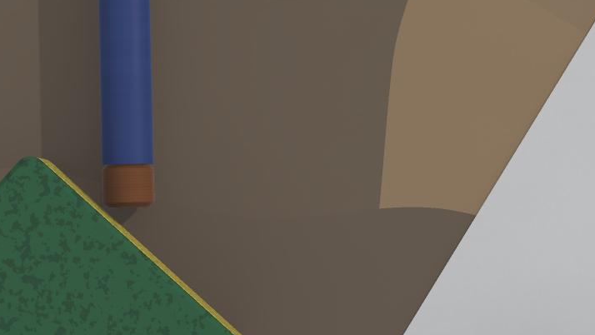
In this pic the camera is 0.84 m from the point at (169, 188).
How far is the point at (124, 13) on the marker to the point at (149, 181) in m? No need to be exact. Around 0.04 m
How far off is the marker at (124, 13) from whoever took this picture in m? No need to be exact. Around 0.83 m
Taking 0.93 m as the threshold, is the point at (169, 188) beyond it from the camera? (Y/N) N
